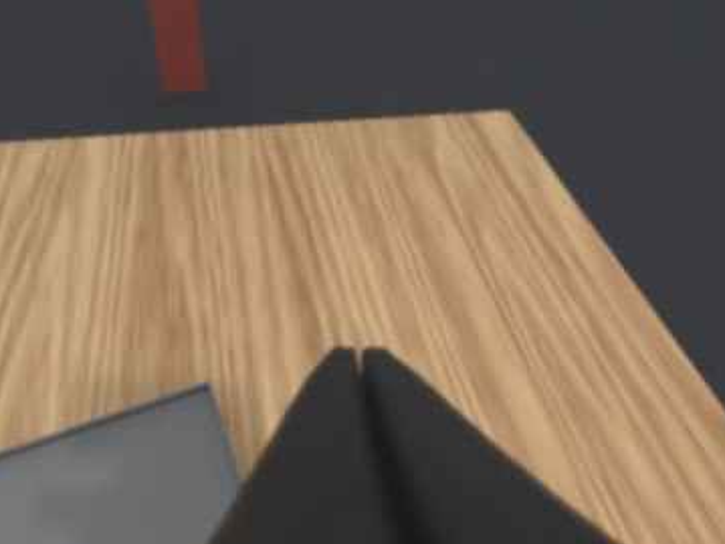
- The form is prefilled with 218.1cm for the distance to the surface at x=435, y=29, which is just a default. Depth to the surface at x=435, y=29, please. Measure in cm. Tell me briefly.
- It's roughly 259.9cm from the lens.
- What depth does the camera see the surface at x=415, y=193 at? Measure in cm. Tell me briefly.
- It's roughly 53.9cm from the lens.
